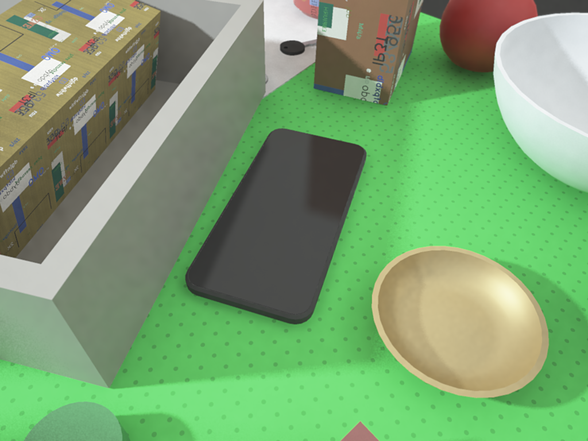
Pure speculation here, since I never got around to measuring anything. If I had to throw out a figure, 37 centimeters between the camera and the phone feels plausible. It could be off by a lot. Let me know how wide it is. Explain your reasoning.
Depth: about 28.2 cm
Edge pixels: (227, 203), (338, 241)
Span in pixels = sqrt((338 - 227)^2 + (241 - 203)^2) = 117 px
Focal length: about 470 px
Actual span = depth * span in pixels / focal length = 28.2 * 117 / 470 = 7.0 cm
